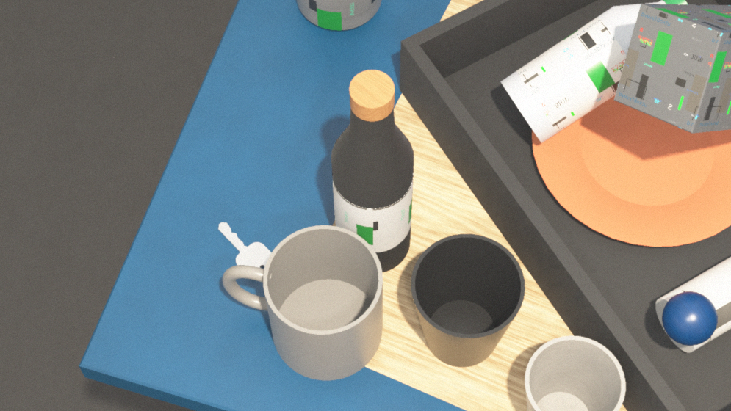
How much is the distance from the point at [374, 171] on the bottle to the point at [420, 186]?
178 mm
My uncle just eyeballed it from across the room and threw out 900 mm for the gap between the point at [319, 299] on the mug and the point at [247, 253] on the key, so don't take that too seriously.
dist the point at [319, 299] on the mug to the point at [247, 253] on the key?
72 mm
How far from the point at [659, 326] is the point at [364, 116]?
321 mm
